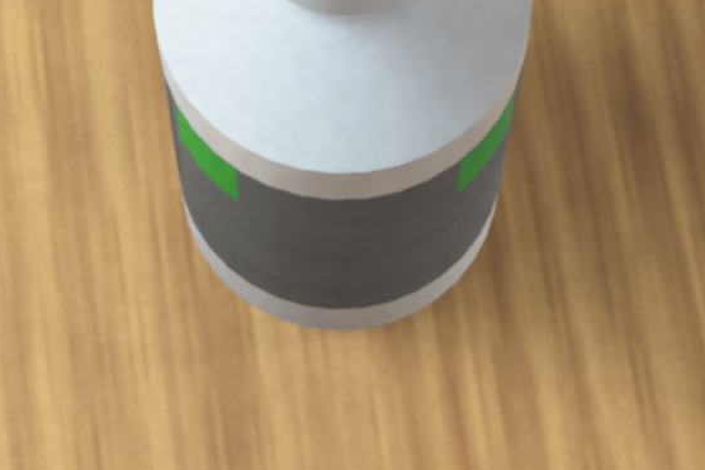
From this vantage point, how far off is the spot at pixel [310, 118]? 41.8 cm.
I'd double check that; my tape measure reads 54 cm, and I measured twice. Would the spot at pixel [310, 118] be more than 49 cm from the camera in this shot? Yes.
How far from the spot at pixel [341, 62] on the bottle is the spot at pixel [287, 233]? 7.2 cm.
